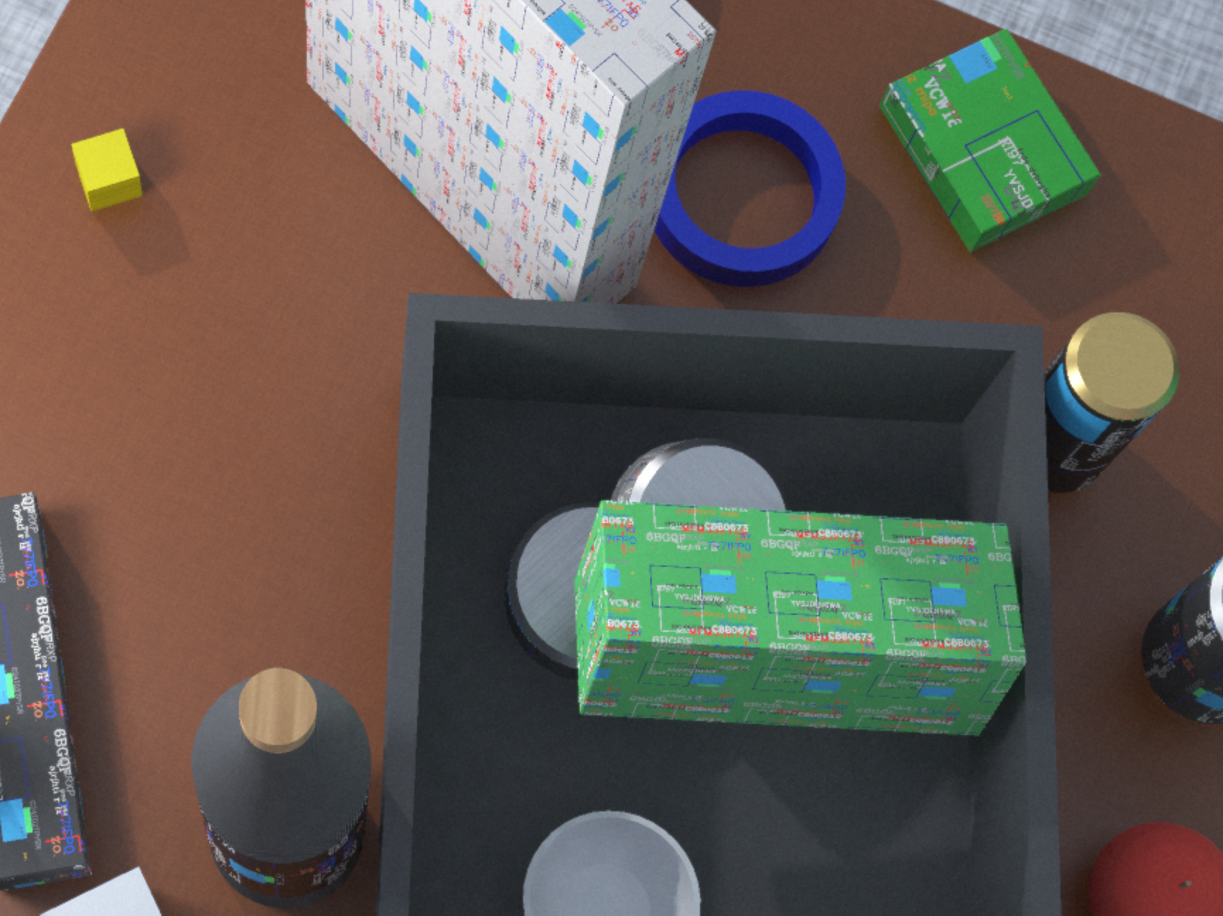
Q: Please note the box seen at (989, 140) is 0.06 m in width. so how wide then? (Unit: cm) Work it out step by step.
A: True size ≈ 6.0 cm (your figure)
So the width is 6.0 cm.
